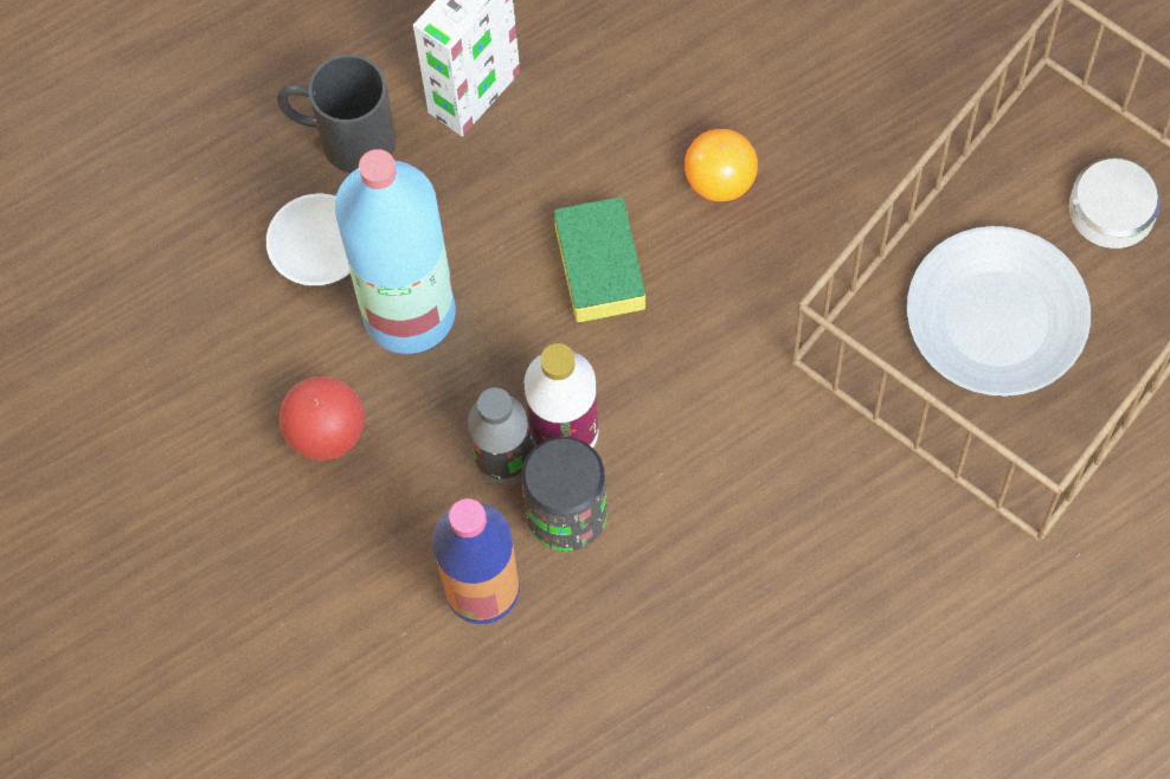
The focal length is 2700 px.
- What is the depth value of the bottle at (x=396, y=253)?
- 2.34 meters
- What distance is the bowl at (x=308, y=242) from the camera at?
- 2.58 meters
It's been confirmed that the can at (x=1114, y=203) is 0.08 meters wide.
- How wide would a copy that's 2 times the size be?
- 0.16 meters
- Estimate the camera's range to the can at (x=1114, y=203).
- 2.51 meters
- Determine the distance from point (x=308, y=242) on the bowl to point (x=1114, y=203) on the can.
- 0.75 meters
